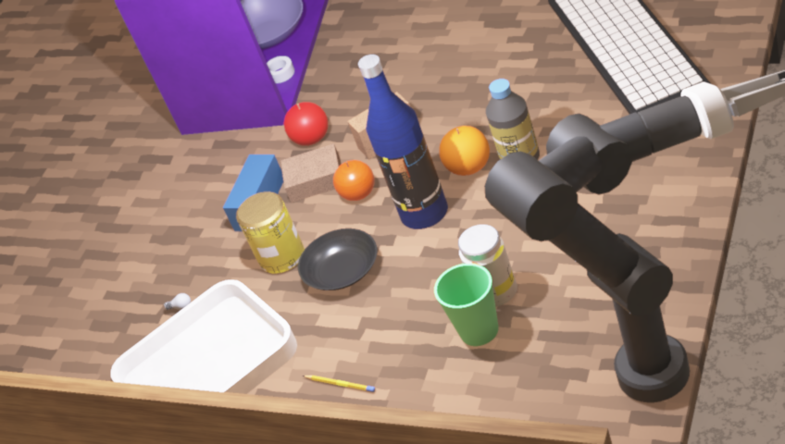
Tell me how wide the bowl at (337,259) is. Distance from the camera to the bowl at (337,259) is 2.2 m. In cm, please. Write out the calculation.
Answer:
Depth ≈ 220.0 cm (given)
Endpoints: (299, 259), (375, 259)
Apparent size = 375 - 299 = 76 px
Focal length ≈ 1470 px
Actual size = depth * apparent size / focal length = 220.0 * 76 / 1470 = 11.4 cm
